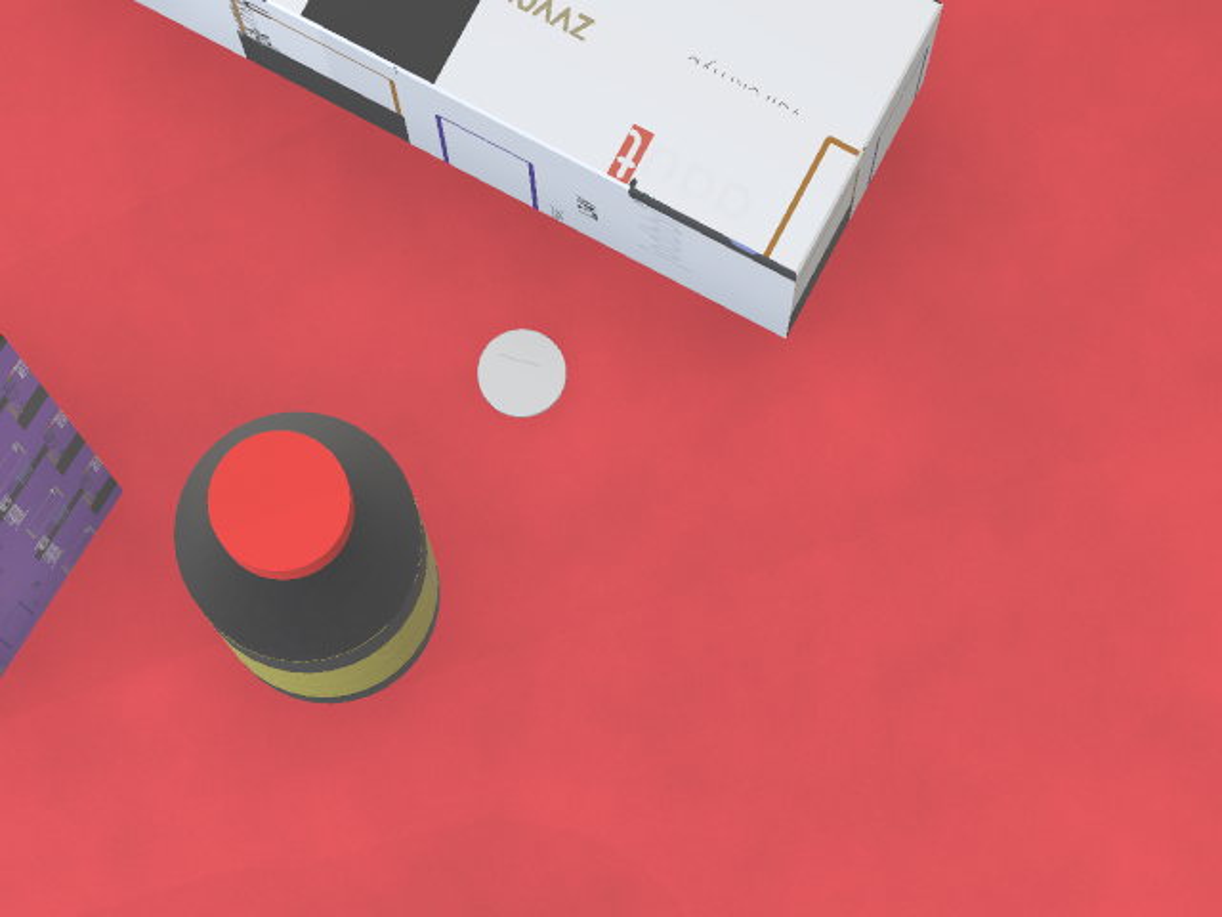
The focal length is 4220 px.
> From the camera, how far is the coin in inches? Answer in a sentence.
The camera is 40.9in from the coin.
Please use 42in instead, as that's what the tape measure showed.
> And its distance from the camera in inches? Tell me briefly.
From what you told me, 42in.
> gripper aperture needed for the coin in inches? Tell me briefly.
0.9in wide.
